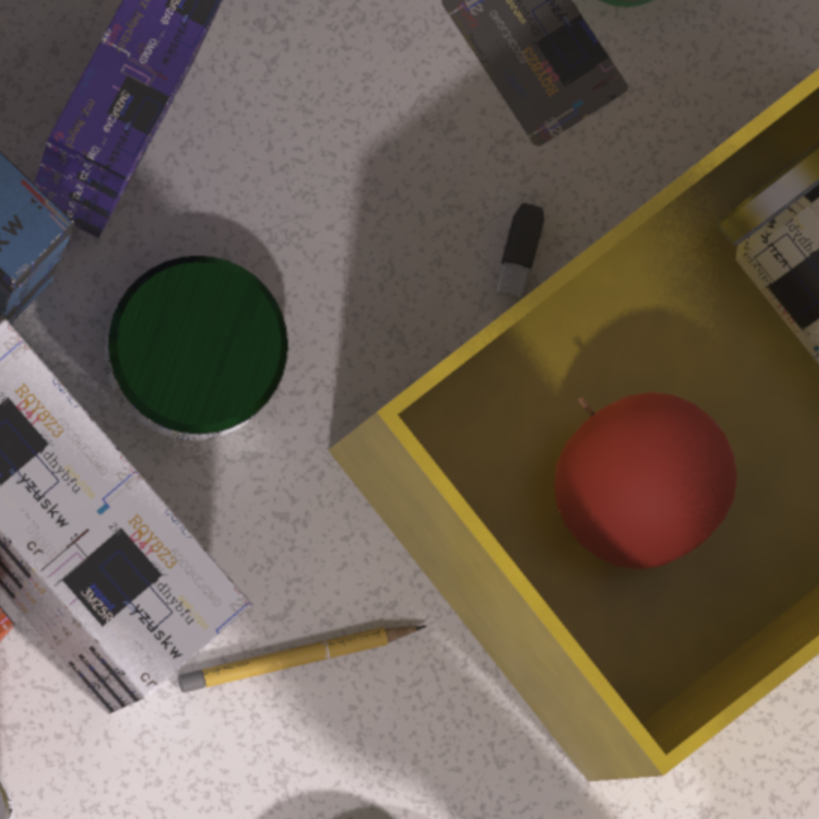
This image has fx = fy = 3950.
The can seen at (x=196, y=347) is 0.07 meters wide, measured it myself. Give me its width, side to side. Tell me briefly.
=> 0.07 meters, as you mentioned.
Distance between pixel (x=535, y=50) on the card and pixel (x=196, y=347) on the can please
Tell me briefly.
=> Straight line: 0.18 meters.
